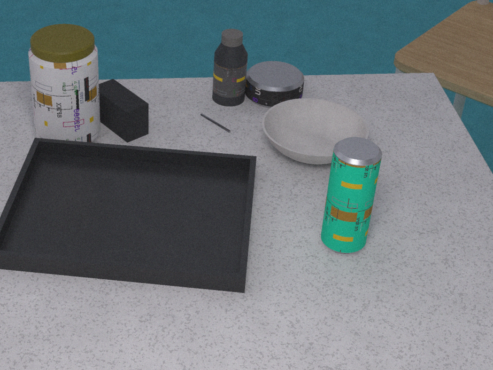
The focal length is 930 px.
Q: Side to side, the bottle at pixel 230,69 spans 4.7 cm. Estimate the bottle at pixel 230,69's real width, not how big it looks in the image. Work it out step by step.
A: Real size ~ 4.7 cm, as given
Answer: 4.7 cm
